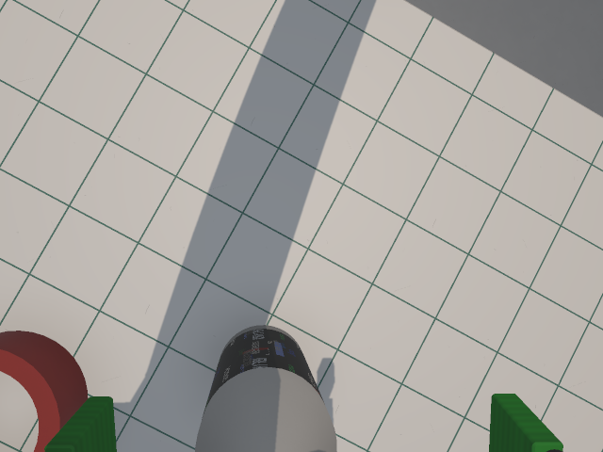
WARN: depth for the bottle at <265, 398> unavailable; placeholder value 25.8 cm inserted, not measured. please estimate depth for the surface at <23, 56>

33 cm.

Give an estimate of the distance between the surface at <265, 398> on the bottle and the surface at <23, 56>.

30.2 cm.

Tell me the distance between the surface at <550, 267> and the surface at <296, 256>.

20.1 cm.

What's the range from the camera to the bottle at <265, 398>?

19.9 cm.

